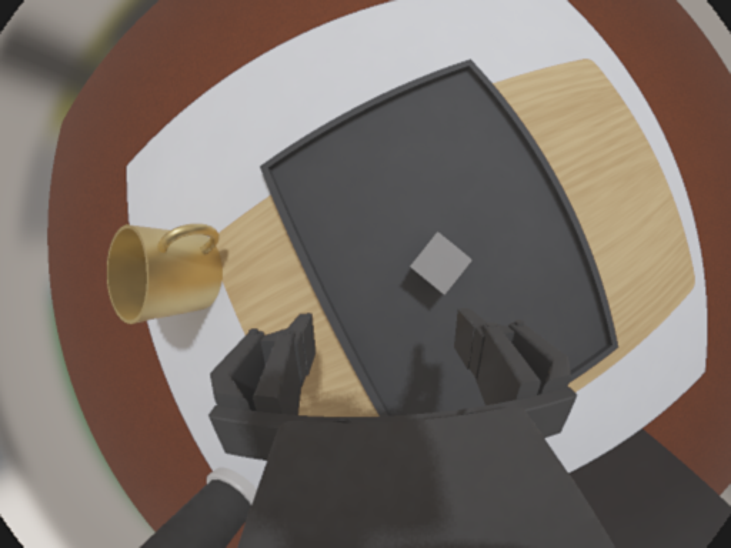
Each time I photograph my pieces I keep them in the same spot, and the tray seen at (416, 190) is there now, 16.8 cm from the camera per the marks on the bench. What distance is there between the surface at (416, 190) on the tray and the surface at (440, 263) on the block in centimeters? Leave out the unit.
5.5
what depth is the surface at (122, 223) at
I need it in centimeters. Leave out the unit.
106.4
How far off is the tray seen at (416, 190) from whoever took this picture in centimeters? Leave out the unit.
16.8
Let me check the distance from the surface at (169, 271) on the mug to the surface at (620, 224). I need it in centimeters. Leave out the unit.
32.3
